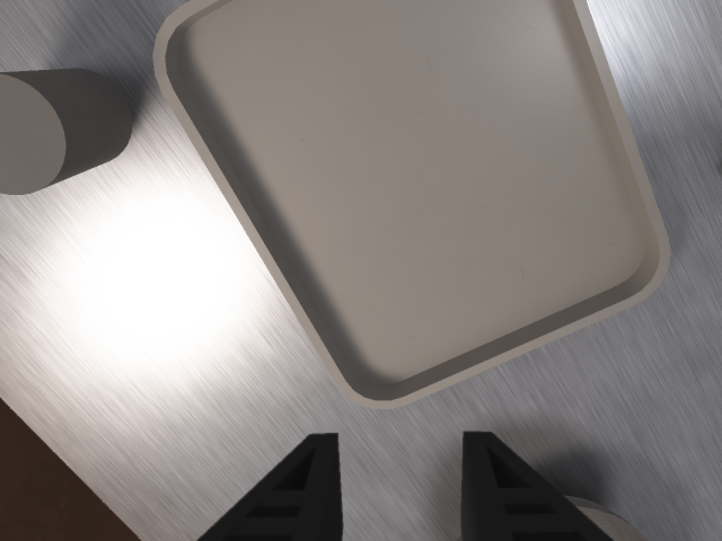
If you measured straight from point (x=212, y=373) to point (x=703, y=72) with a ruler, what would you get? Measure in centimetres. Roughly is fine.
About 37 centimetres
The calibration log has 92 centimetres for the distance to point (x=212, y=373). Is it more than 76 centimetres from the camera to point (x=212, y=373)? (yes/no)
Yes
